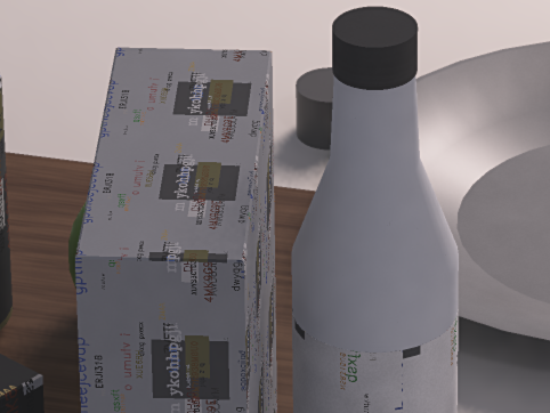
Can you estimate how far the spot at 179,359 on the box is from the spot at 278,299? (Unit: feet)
1.1
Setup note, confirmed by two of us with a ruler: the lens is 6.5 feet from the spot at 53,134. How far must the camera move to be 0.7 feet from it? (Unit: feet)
5.8
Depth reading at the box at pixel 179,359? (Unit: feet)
5
